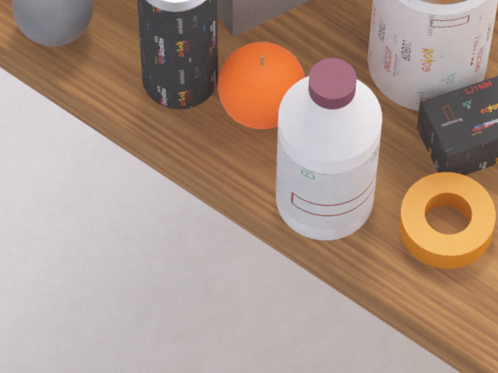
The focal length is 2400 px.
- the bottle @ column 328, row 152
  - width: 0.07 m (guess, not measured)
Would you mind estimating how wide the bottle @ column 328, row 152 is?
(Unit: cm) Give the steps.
Distance from the camera: about 154.6 cm
Edge pixels: (277, 146), (378, 152)
Span in the image = sqrt((378 - 277)^2 + (152 - 146)^2) = 101 px
True span = distance from the camera * span in the image / focal length = 154.6 * 101 / 2400 = 6.5 cm
